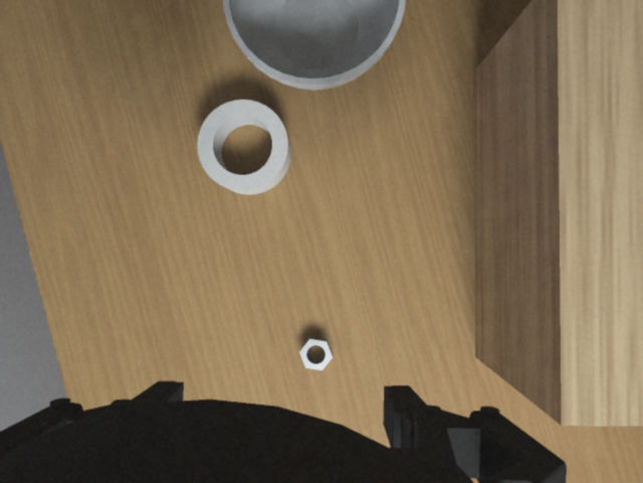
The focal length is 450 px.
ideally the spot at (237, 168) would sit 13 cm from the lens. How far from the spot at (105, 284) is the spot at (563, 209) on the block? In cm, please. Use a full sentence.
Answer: From the spot at (563, 209) on the block to the spot at (105, 284) it is 23.6 cm.
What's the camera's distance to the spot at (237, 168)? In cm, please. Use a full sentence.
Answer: The spot at (237, 168) sits 25.9 cm from the camera.
